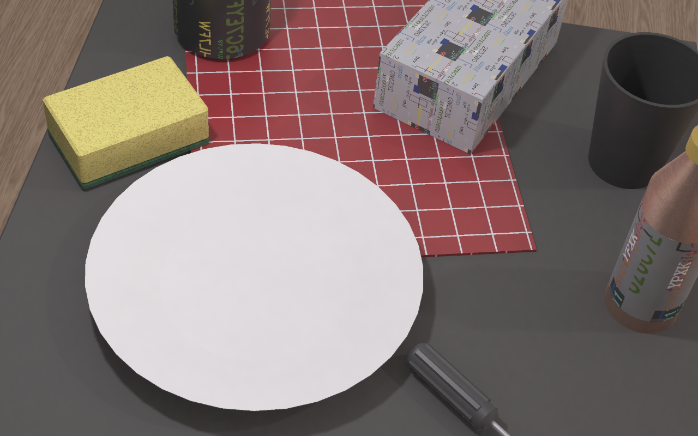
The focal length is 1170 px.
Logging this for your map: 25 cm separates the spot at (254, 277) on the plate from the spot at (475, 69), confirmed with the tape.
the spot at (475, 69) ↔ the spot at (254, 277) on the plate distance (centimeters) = 25
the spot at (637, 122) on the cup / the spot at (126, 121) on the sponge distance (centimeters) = 39.3
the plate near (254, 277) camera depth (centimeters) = 86.6
